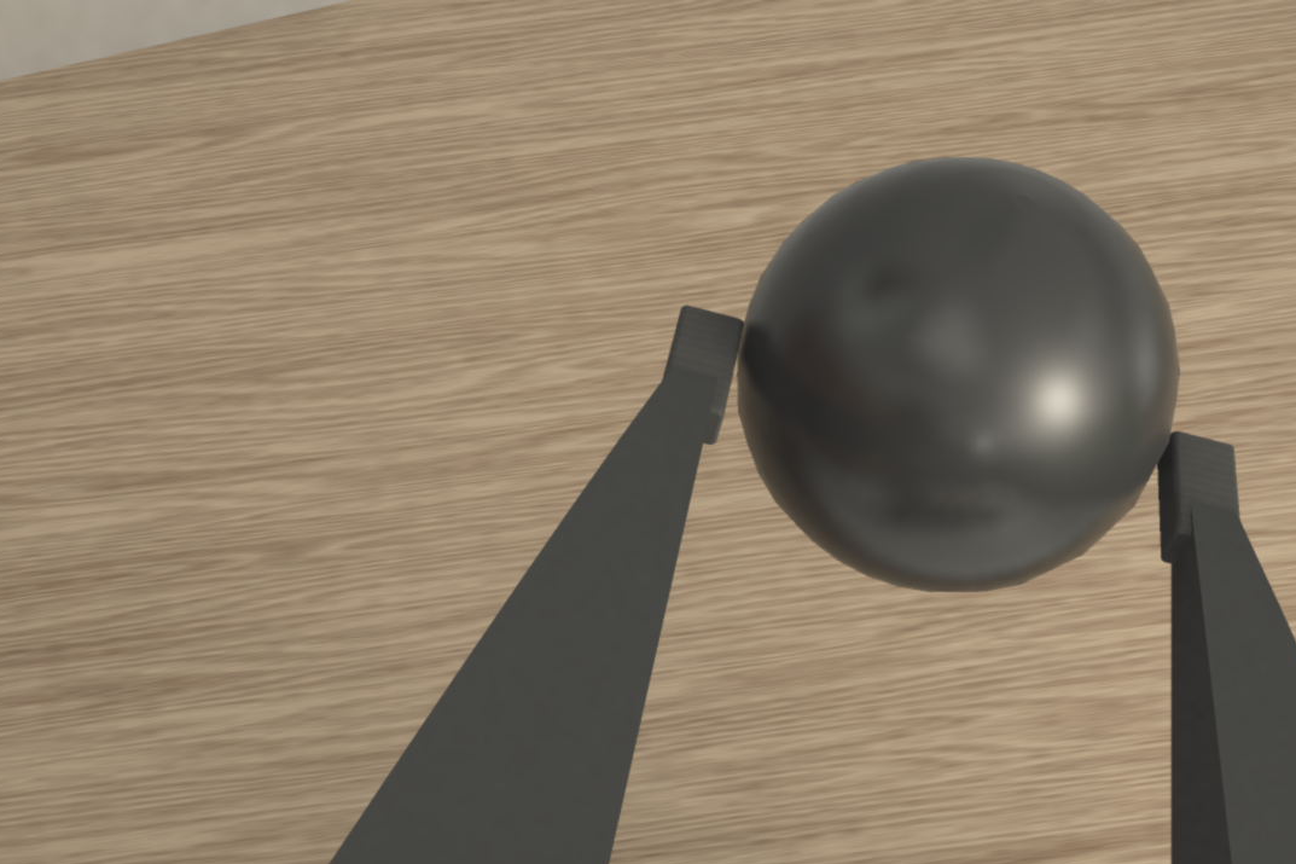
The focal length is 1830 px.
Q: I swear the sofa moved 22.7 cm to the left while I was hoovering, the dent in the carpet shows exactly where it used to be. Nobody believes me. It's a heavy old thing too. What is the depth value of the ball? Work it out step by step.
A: True size ≈ 6.4 cm
Edges: (737, 374), (1179, 374)
Size in pixels = 1179 - 737 = 442 px
Depth = focal length * true size / size in pixels = 1830 * 6.4 / 442 = 26.5 cm
